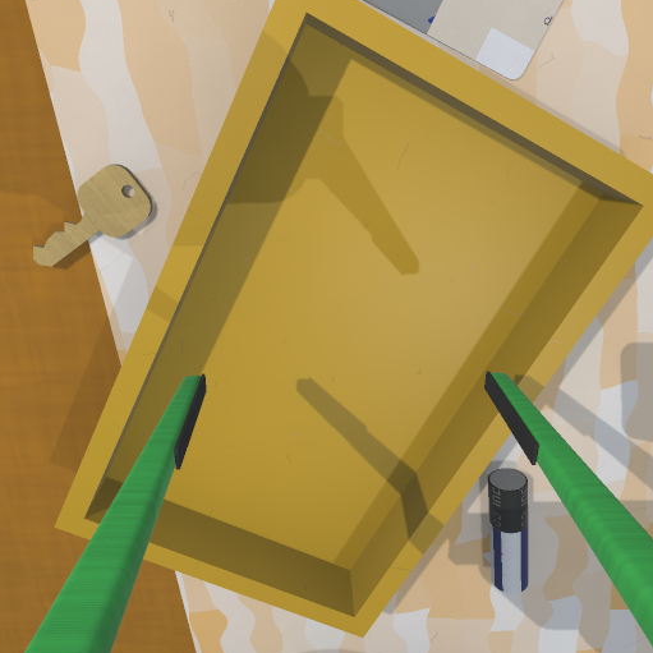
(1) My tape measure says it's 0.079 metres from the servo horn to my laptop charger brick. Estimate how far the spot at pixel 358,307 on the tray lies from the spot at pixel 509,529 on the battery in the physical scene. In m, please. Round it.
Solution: About 0.1 metres
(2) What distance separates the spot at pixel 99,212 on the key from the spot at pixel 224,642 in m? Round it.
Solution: About 0.19 metres
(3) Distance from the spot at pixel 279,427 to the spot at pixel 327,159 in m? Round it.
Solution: About 0.1 metres
